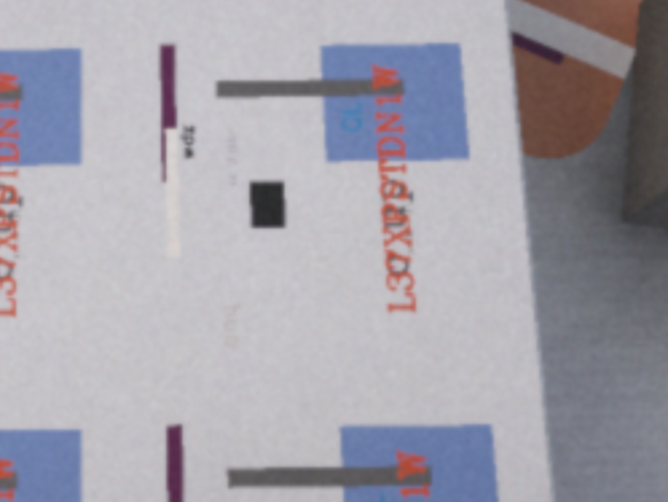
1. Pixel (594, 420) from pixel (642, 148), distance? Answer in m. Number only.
0.042
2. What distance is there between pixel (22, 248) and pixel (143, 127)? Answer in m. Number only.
0.023
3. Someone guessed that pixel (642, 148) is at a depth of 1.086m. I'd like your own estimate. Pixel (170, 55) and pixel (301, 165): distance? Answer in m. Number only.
0.024
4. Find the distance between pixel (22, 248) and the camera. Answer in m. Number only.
0.16
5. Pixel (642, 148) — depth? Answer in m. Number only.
0.197
